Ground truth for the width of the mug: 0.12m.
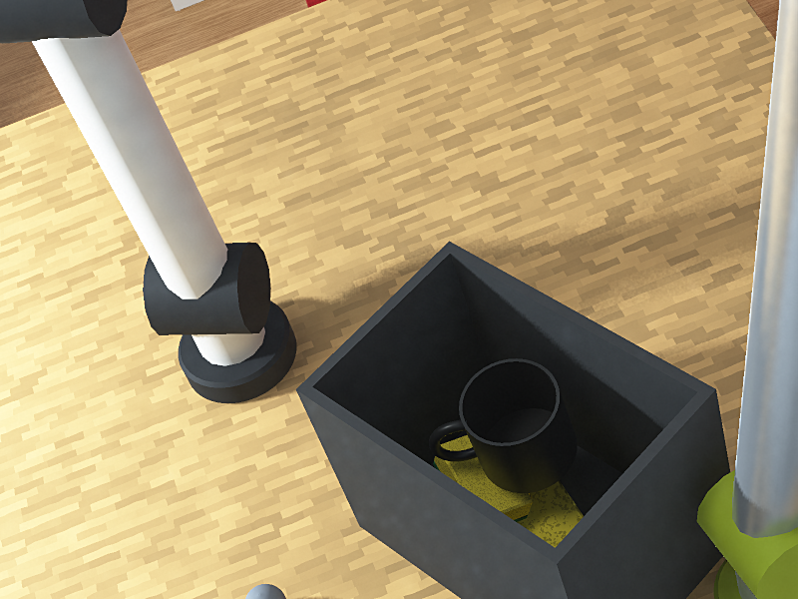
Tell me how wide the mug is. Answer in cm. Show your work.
Physical size = 12.0 cm (your figure)
Answer: 12.0 cm
